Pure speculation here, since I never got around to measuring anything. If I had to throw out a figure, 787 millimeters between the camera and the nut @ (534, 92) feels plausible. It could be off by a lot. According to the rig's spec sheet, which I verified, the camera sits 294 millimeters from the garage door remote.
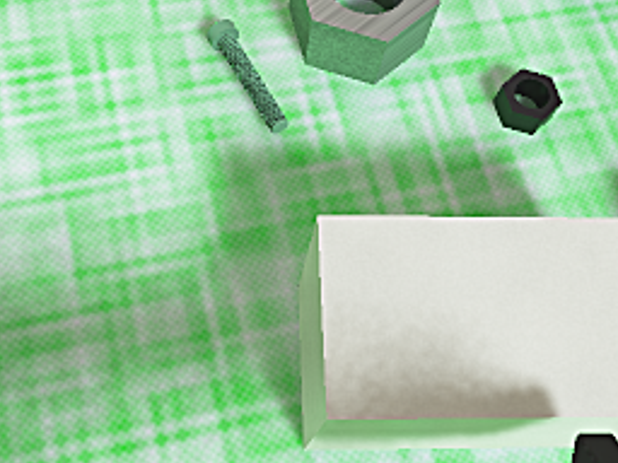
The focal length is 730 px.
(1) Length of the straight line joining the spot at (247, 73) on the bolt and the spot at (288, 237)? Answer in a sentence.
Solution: The 3D distance between the spot at (247, 73) on the bolt and the spot at (288, 237) comes to 51 millimeters.
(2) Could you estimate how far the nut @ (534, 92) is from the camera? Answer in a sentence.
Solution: Relative to the camera, the nut @ (534, 92) sits at a depth of 228 millimeters.
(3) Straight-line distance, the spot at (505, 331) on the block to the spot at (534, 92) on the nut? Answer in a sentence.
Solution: In the real scene, the spot at (505, 331) on the block and the spot at (534, 92) on the nut are separated by 104 millimeters, point to point.
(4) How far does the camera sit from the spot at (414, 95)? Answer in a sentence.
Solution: The distance between the lens and the spot at (414, 95) is 228 millimeters.
